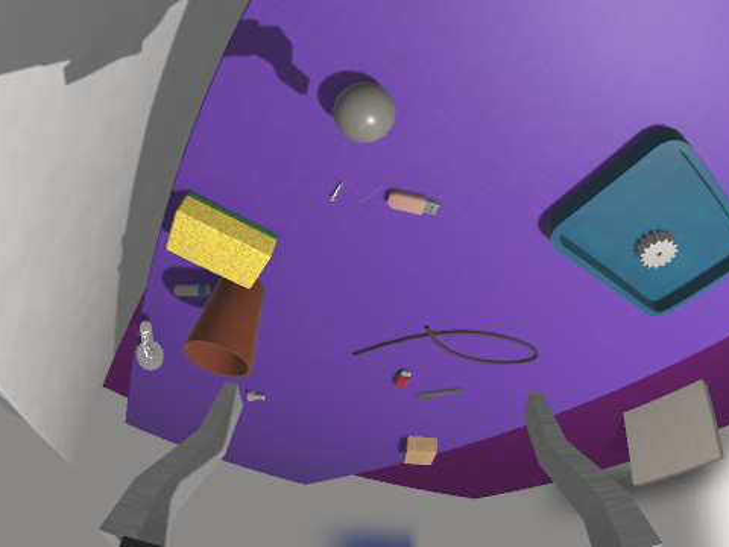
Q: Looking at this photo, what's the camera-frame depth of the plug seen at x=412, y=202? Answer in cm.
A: In camera coordinates, the plug seen at x=412, y=202 has a depth of 35 cm.
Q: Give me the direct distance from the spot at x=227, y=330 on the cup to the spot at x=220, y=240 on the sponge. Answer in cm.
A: As the crow flies, the spot at x=227, y=330 on the cup to the spot at x=220, y=240 on the sponge is 9.3 cm.
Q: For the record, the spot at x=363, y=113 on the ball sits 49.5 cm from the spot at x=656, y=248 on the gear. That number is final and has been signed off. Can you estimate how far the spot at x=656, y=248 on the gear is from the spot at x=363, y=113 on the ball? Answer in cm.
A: The Euclidean distance from the spot at x=363, y=113 on the ball to the spot at x=656, y=248 on the gear measures 49.5 cm.
